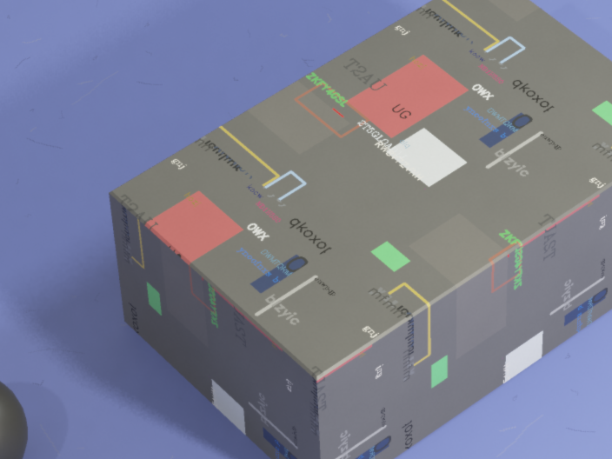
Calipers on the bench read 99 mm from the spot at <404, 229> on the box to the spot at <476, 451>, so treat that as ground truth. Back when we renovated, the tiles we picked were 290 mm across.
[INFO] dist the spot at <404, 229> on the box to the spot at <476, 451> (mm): 99
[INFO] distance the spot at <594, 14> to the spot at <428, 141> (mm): 201
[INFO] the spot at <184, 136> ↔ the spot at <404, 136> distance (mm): 153
